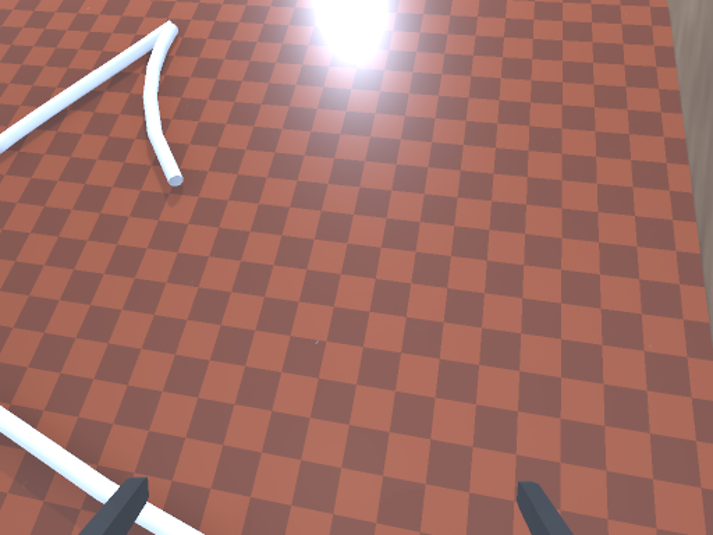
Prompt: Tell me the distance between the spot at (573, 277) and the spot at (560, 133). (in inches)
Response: It comes to 3 inches.

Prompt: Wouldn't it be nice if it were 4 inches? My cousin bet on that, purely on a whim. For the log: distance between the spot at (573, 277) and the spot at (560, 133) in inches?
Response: ~3 inches

